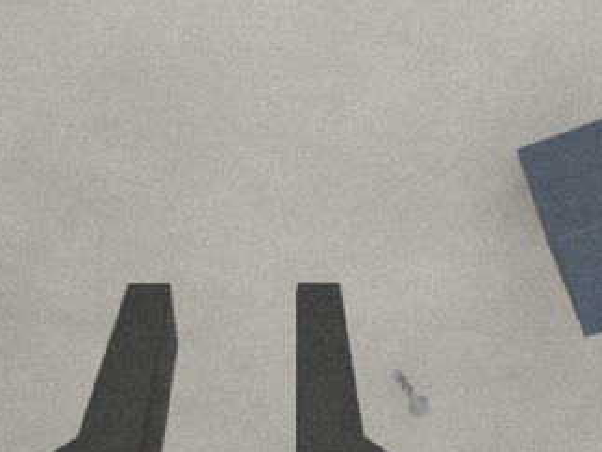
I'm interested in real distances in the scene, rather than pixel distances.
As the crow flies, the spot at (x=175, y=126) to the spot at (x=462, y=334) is 11.9 cm.
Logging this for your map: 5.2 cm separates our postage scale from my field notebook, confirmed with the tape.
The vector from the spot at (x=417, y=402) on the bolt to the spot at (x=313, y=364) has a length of 19.3 cm.
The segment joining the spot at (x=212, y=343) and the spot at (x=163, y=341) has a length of 16.6 cm.
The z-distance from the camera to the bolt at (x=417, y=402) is 30.4 cm.
